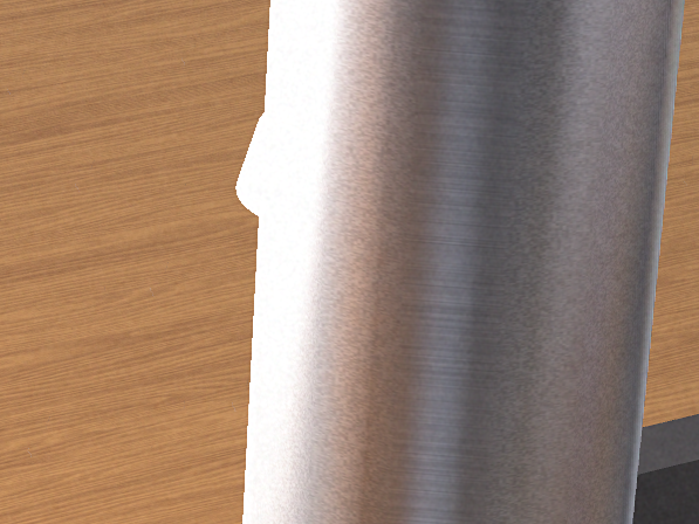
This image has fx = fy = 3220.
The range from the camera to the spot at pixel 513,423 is 651 mm.
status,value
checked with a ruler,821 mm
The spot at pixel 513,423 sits 821 mm from the camera.
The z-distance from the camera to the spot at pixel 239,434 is 3284 mm.
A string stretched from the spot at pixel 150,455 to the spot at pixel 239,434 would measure 98 mm.
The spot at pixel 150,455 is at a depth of 3245 mm.
